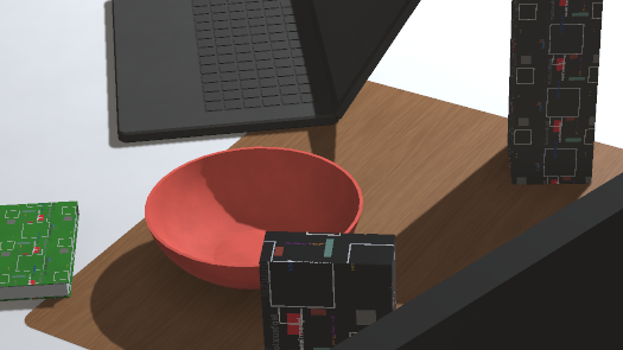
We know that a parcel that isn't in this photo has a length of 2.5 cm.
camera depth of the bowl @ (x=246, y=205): 159.3 cm.
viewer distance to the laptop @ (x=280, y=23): 189.3 cm.
